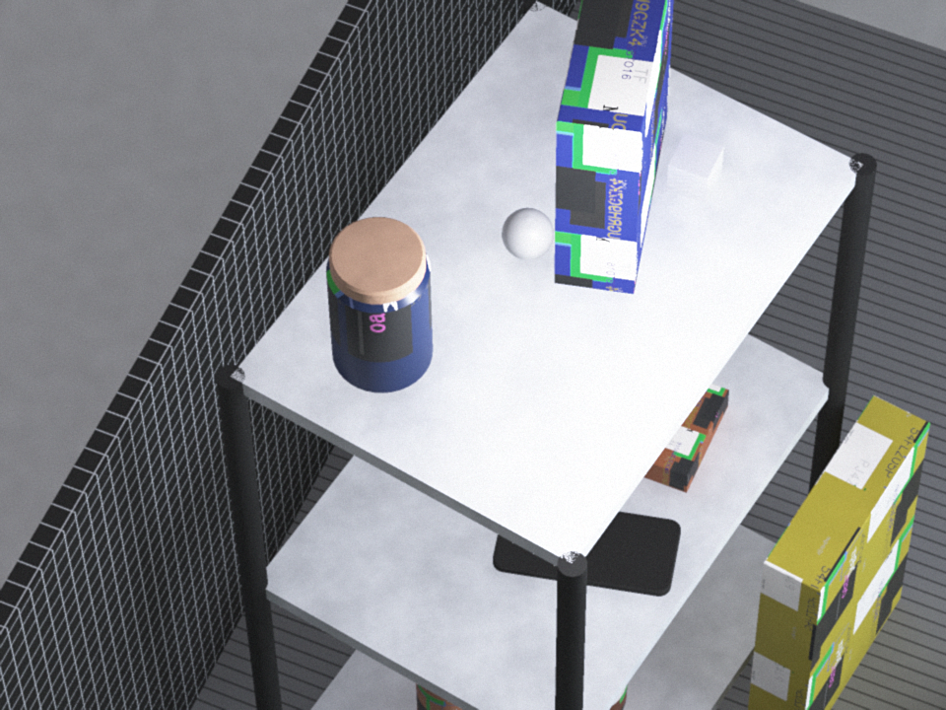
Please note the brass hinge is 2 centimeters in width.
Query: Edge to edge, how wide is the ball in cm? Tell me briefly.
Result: About 4 centimeters across.
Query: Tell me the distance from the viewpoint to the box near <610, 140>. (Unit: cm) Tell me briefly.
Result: About 269 centimeters.
